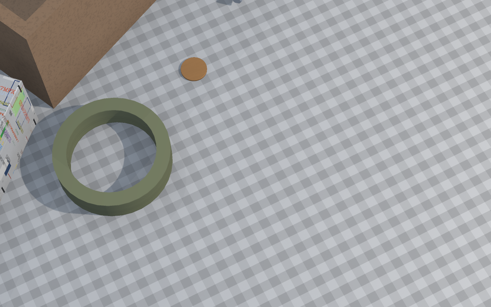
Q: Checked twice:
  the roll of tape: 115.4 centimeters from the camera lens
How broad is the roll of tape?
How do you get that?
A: Distance from the camera = 115.4 cm (from the question)
Endpoints: (58, 180), (168, 133)
Apparent size = √((168 - 58)² + (180 - 133)²) = 120 px
Focal length ≈ 1030 px
Actual size = distance from the camera × apparent size / focal length = 115.4 × 120 / 1030 = 13.4 cm
